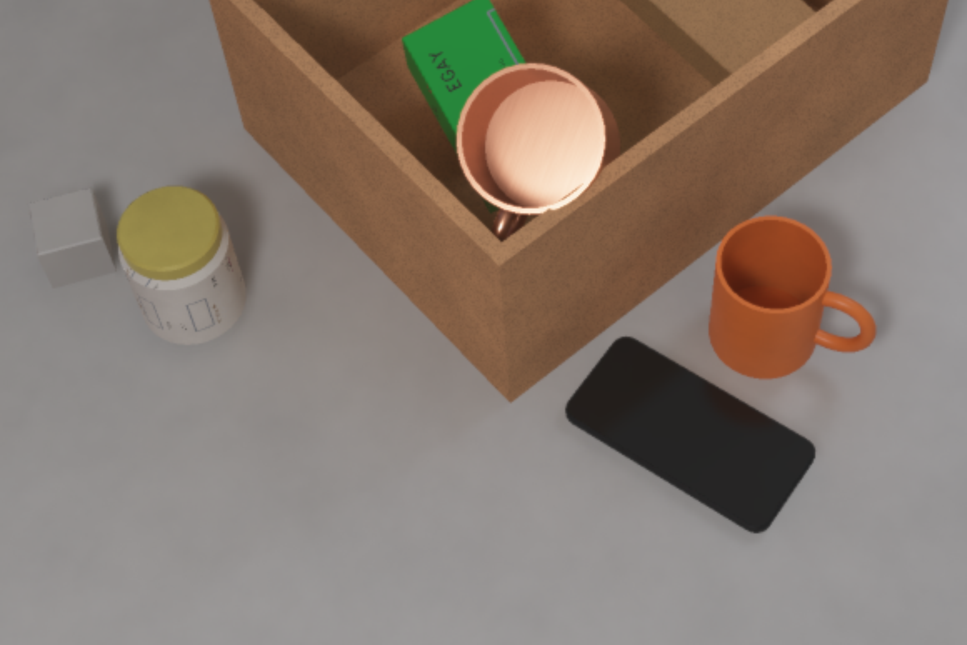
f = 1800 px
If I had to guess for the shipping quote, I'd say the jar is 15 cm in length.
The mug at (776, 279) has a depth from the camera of 120.8 cm.
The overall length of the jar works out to 10.9 cm.
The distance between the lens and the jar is 113.1 cm.
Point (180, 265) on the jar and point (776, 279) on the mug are 39.3 cm apart.
